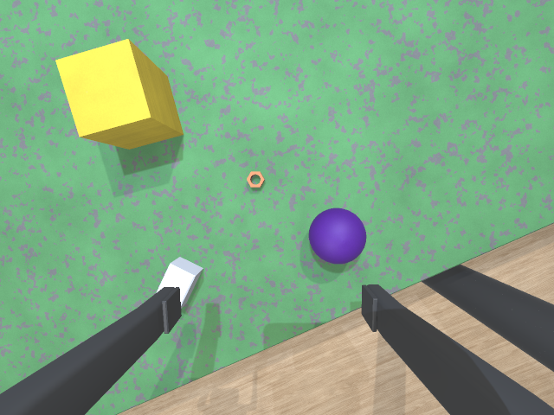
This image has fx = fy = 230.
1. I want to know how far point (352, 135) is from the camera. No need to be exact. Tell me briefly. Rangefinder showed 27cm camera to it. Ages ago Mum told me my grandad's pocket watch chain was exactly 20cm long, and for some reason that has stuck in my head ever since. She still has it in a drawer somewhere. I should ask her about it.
The range from the camera to point (352, 135) is 27cm.
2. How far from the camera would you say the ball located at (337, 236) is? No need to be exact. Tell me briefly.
The scene depth at the ball located at (337, 236) is 22cm.
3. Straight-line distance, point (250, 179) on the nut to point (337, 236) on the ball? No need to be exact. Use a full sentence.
As the crow flies, point (250, 179) on the nut to point (337, 236) on the ball is 12cm.
